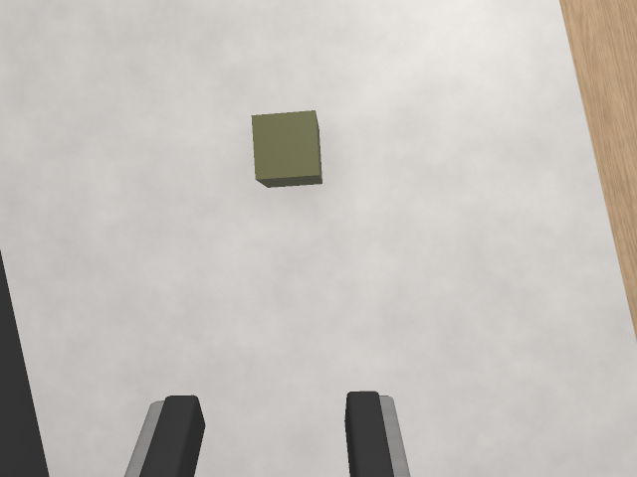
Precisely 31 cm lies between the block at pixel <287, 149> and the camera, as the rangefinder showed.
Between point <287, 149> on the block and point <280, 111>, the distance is 7 cm.
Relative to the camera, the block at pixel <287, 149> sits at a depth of 31 cm.
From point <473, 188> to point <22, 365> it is 71 cm.
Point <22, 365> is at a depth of 61 cm.
